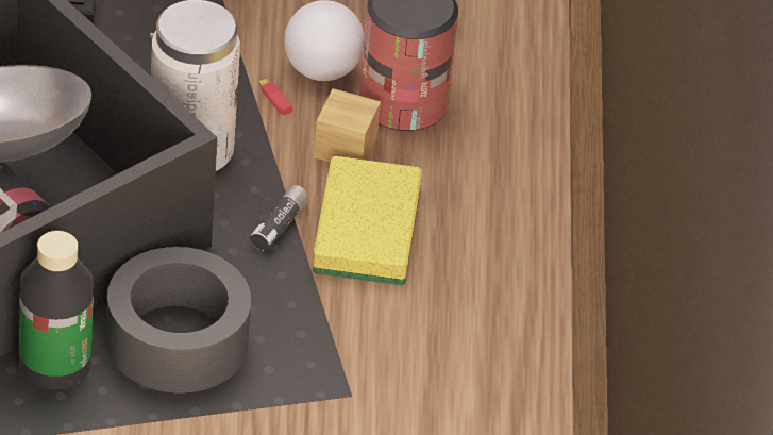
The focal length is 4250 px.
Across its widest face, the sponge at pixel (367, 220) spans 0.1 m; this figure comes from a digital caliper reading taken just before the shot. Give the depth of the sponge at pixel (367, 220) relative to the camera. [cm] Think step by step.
Physical span = 10.0 cm (given)
Opposite edges: (322, 213), (414, 228)
Span in pixels = √((414 − 322)² + (228 − 213)²) = 93 px
Distance from the camera = focal length × physical span ÷ span in pixels = 4250 × 10.0 ÷ 93 = 457.0 cm
